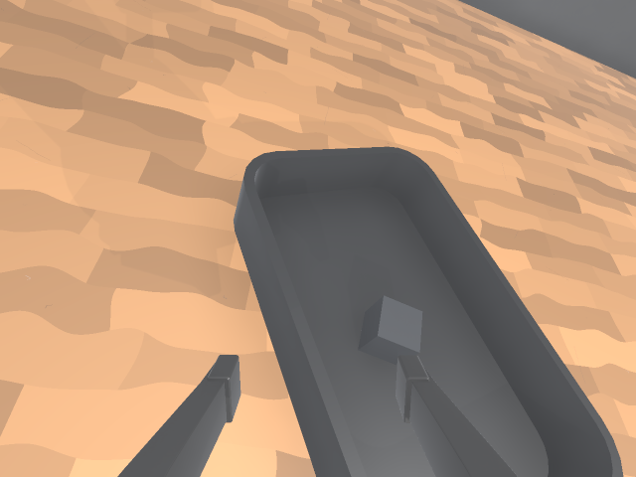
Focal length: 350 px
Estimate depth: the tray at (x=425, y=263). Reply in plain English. 26.6 cm or so.
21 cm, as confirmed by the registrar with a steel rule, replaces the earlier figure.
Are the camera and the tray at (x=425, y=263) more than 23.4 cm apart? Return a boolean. false
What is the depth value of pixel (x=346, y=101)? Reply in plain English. That's 28.2 cm.
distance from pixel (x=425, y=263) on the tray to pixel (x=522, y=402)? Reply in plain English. 8.4 cm
